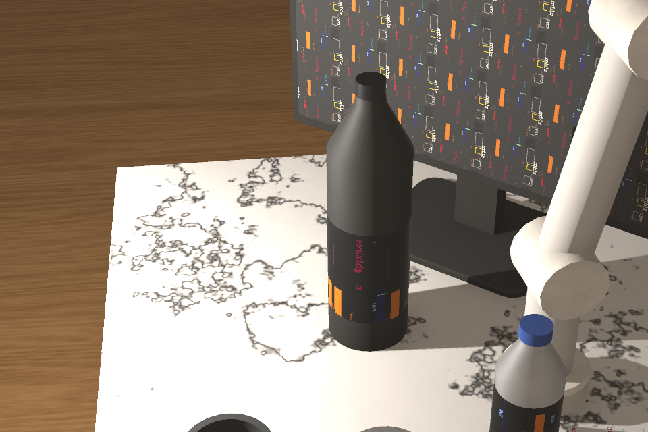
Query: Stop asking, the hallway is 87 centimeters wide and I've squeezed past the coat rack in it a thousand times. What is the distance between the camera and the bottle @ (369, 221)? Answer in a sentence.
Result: The range from the camera to the bottle @ (369, 221) is 116.9 centimeters.
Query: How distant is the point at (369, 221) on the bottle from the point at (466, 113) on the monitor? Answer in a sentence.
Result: As the crow flies, the point at (466, 113) on the monitor to the point at (369, 221) on the bottle is 24.5 centimeters.
